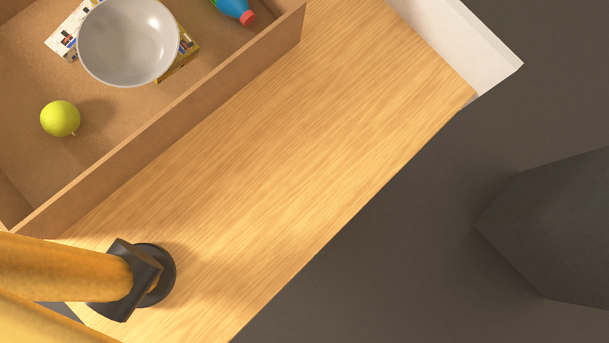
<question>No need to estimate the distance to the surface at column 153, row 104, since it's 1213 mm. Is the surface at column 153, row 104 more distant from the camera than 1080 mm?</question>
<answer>Yes</answer>
